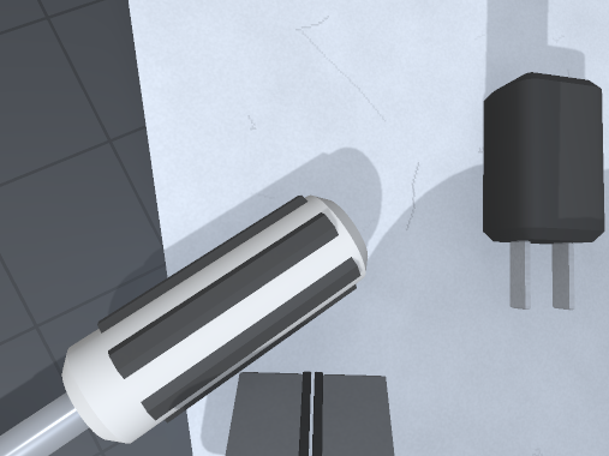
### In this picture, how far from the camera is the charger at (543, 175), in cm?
It's about 12.1 cm away.

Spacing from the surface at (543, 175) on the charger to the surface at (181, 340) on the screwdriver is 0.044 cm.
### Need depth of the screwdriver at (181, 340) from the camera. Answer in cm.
Somewhere near 10 cm.

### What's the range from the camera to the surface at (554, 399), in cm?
14.2 cm from the camera.

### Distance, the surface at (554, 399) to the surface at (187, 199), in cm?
About 11.1 cm, straight-line.

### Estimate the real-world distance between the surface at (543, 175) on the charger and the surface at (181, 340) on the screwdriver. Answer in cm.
About 8.8 cm, going by the photo. Is 0.044 cm a typo?

